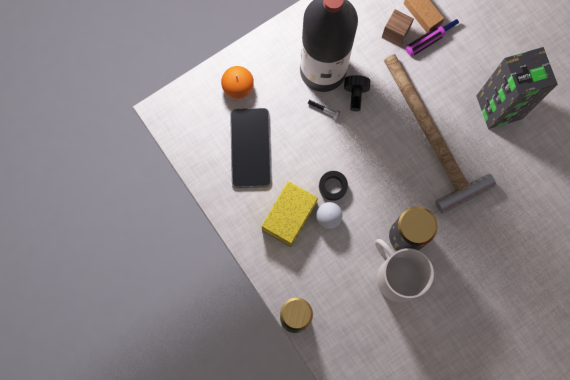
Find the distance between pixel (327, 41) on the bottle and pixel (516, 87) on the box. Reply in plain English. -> Just about 1 ft.
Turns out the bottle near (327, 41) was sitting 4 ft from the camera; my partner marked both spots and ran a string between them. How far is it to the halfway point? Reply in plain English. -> That comes to 2 ft.
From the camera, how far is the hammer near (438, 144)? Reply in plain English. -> 5 ft from the camera.
